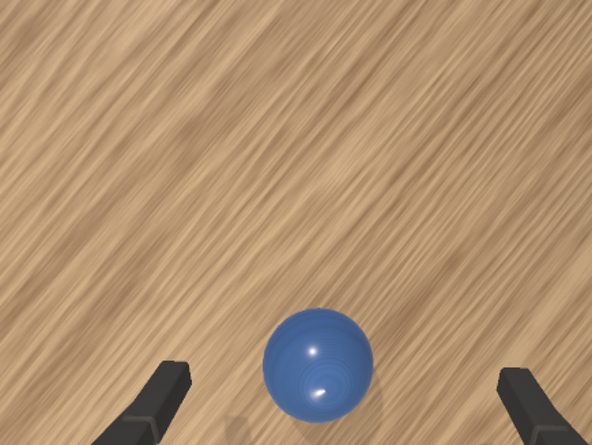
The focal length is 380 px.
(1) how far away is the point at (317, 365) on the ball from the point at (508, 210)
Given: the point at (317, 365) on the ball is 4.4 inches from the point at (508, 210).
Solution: 4.4 inches, going by the figure you gave.
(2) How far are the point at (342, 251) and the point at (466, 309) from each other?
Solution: Straight line: 2.5 inches.
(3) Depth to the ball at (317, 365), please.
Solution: 4.6 inches.
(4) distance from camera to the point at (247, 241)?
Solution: 6 inches from the camera.
